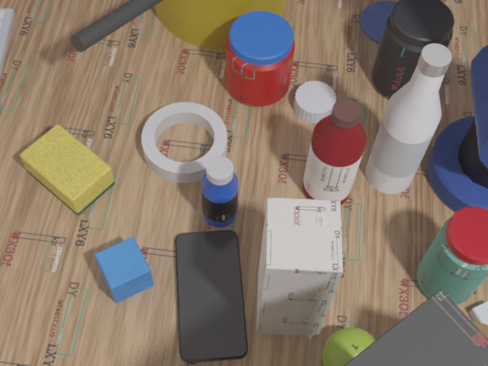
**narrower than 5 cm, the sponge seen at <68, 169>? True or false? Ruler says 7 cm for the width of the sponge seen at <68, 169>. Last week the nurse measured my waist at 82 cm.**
False

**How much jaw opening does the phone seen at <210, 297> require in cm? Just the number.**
8

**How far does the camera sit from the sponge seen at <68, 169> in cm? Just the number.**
87

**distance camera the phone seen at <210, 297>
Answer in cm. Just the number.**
82

